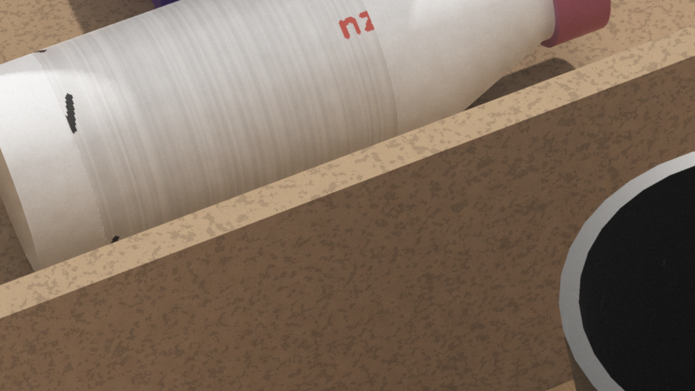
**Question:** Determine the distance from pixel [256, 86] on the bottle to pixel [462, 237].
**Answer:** 7.4 cm

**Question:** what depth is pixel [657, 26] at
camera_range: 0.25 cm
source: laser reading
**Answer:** 0.25 cm can't be right. It looks like about 53.3 cm.

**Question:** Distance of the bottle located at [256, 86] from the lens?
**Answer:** 47.4 cm

